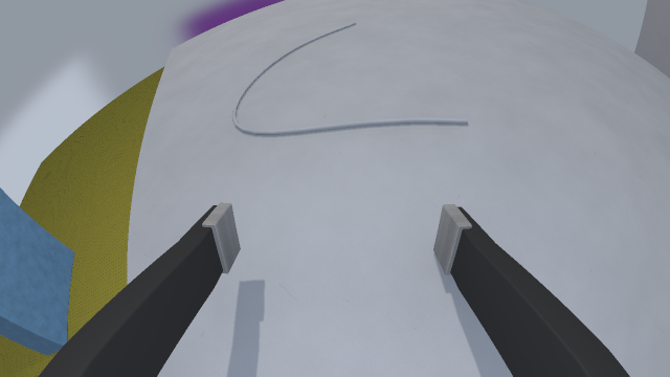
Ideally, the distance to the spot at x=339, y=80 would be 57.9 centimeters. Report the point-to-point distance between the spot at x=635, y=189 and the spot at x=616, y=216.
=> around 4.6 centimeters
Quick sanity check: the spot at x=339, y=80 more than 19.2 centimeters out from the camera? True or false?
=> true
